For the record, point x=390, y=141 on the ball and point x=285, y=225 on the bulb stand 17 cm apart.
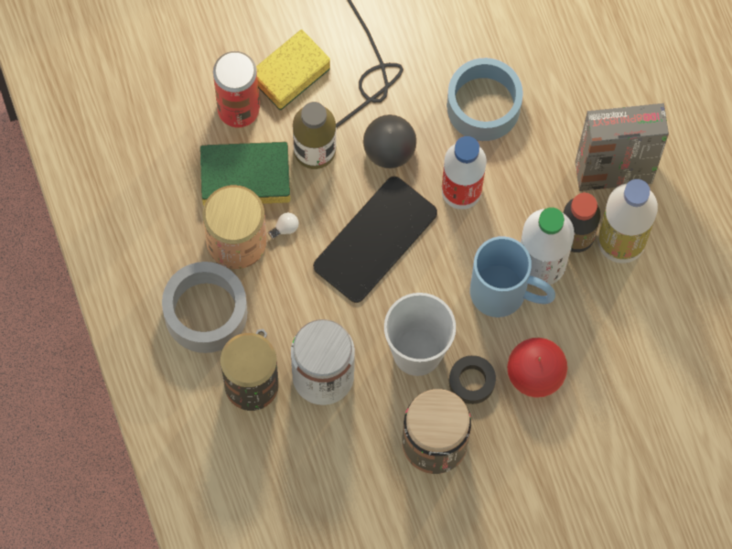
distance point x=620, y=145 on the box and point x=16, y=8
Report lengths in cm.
82

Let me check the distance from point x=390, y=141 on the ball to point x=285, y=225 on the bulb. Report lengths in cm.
17

